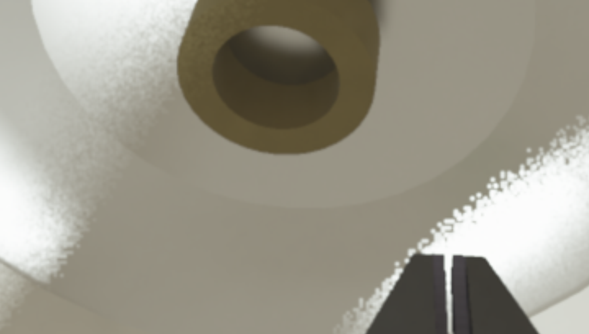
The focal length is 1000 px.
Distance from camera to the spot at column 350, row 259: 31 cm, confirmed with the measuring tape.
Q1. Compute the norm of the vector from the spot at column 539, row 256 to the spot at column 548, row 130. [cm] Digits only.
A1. 4

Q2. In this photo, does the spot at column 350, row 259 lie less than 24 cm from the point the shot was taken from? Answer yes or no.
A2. No.

